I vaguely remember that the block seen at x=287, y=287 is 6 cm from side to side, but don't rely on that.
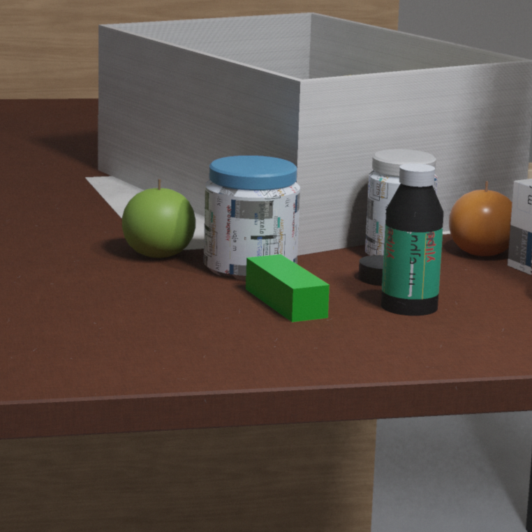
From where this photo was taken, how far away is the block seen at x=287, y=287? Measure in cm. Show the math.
True size ≈ 4.5 cm
Endpoints: (273, 308), (300, 266)
Size in the image = √((300 - 273)² + (308 - 266)²) = 50 px
Focal length ≈ 1550 px
Depth = focal length × true size / size in the image = 1550 × 4.5 / 50 = 139.5 cm
